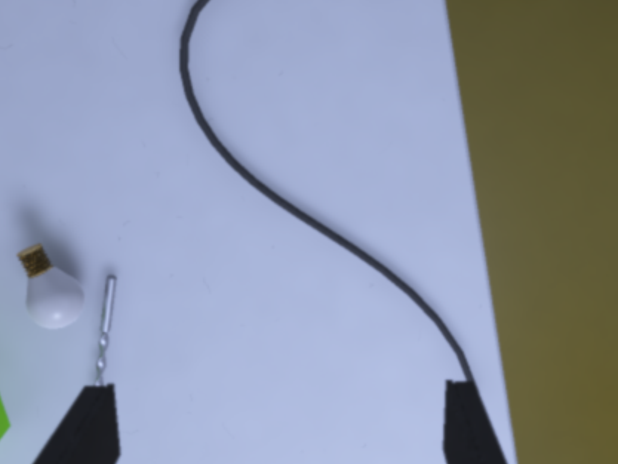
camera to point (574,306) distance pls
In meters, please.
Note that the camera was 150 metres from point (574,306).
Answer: That 150 metres doesn't fit this picture. I'd estimate 1.145 metres.
